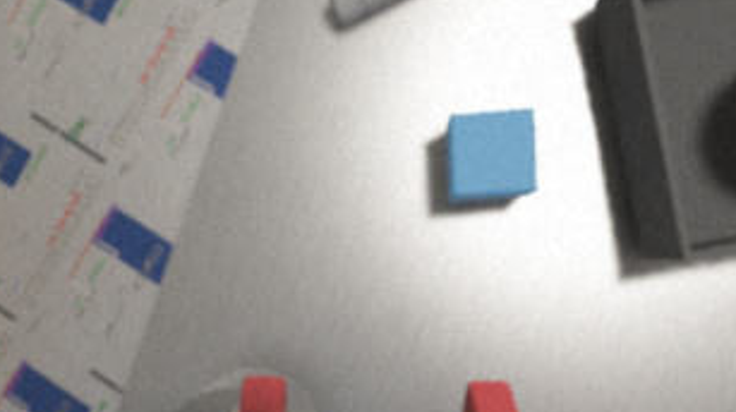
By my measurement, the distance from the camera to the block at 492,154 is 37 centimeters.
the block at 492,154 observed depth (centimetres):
37
